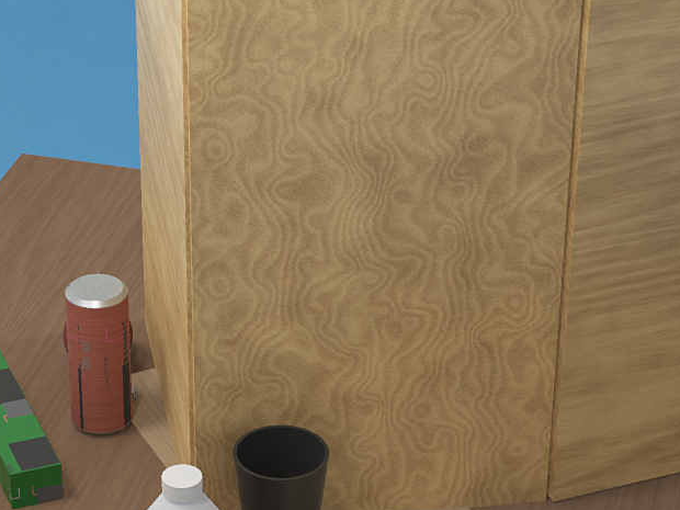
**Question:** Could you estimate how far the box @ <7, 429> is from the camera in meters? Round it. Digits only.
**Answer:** 2

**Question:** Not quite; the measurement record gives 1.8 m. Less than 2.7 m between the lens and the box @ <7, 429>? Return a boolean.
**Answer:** true

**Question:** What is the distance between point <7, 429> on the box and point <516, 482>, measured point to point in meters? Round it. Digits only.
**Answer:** 0.4

